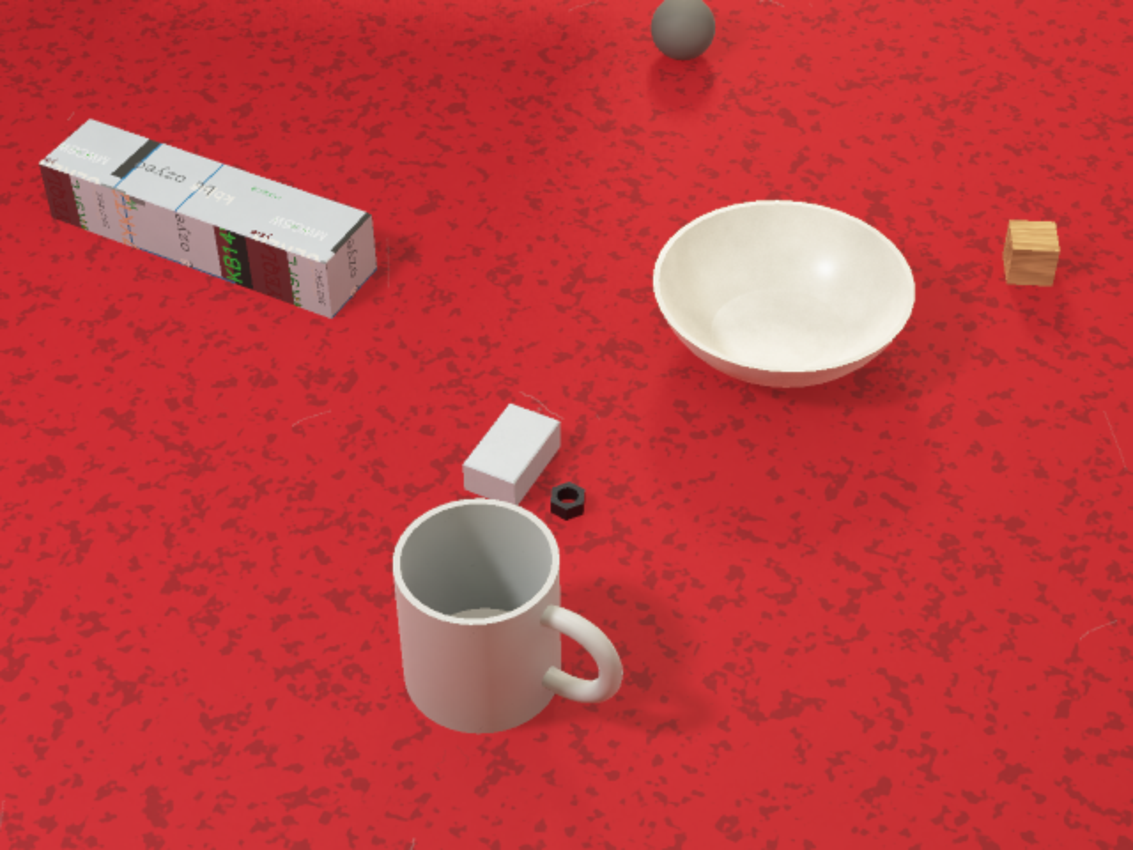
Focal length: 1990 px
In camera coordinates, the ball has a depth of 47.6 inches.
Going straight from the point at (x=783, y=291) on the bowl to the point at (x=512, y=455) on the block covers 7.8 inches.
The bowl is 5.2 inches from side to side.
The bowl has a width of 5.2 inches.
